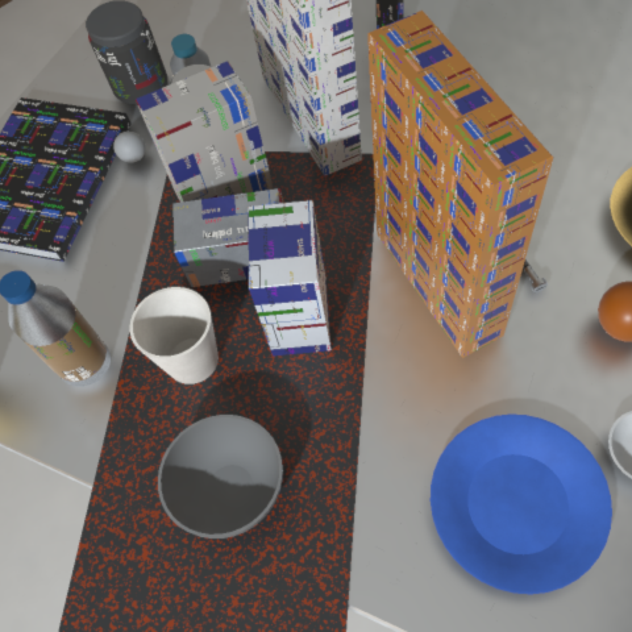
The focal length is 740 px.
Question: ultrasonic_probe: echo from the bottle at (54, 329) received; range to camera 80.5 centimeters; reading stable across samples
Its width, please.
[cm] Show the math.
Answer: Depth ≈ 80.5 cm, as given
Opposite edges: (30, 348), (72, 306)
Size in pixels = √((72 − 30)² + (348 − 306)²) = 59 px
Real size = depth × size in pixels ÷ focal length = 80.5 × 59 ÷ 740 = 6.4 cm
